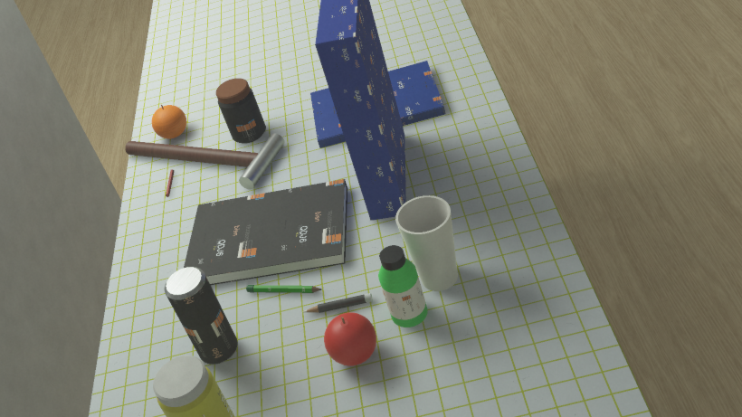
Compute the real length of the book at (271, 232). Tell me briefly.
Looks like 24 centimetres.

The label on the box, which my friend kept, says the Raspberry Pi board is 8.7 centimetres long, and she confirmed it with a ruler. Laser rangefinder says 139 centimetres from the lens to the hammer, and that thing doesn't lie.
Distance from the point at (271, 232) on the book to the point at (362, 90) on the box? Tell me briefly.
I get 26 centimetres.

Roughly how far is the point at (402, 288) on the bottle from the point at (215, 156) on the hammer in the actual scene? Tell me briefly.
49 centimetres

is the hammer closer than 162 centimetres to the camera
Yep.

